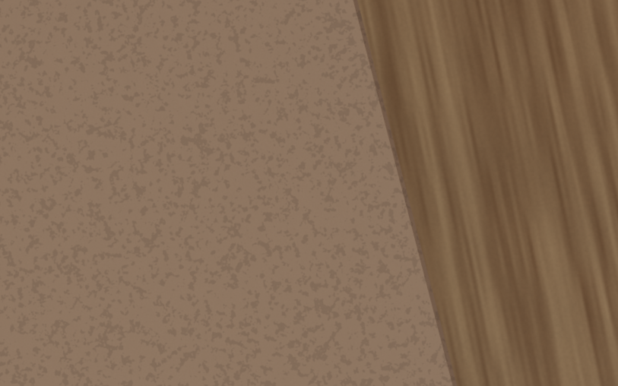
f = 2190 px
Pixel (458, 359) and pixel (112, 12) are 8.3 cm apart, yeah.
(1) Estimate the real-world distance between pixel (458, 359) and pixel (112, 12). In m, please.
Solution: 0.083 m
